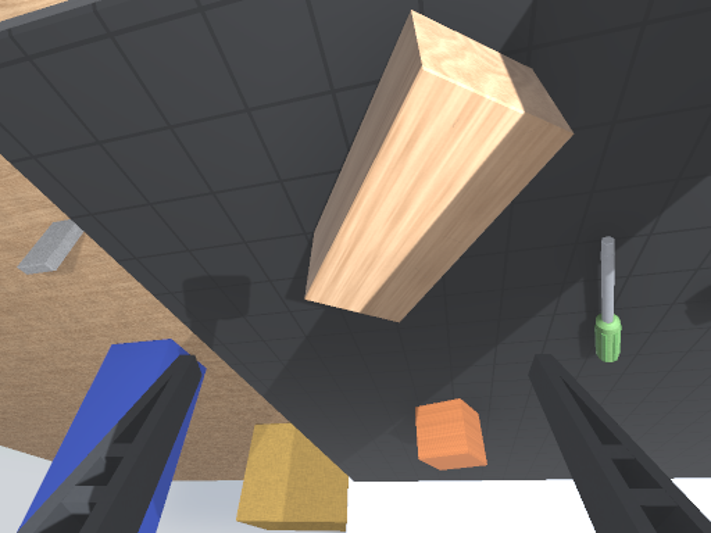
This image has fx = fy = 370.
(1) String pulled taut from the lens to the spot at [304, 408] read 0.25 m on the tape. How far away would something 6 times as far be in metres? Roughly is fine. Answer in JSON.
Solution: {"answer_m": 1.5}
